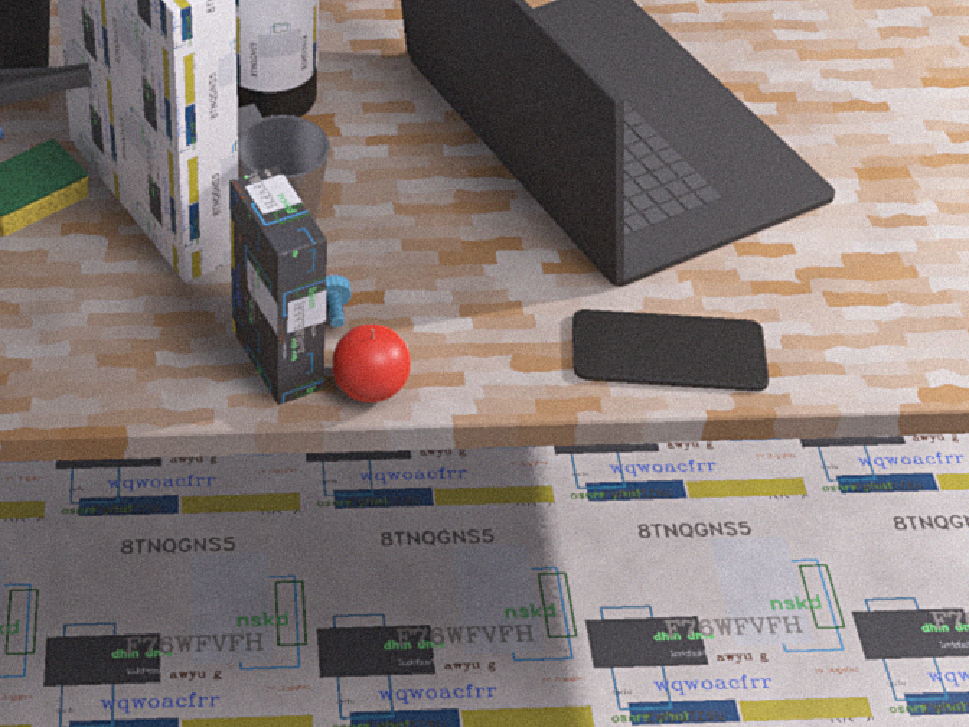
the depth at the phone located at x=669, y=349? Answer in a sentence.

The range from the camera to the phone located at x=669, y=349 is 1.59 meters.

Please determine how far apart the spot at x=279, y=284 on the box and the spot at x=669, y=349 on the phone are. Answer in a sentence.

The straight-line distance between the spot at x=279, y=284 on the box and the spot at x=669, y=349 on the phone is 0.35 meters.

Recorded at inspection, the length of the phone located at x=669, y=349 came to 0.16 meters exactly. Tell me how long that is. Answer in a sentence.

The span of the phone located at x=669, y=349 along its longest direction is 0.16 meters.

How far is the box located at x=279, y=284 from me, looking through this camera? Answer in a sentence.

Along the camera's viewing axis, the box located at x=279, y=284 is 1.5 meters out.

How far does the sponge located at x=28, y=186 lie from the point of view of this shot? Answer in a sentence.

Measured from the camera, the sponge located at x=28, y=186 is 1.74 meters away.

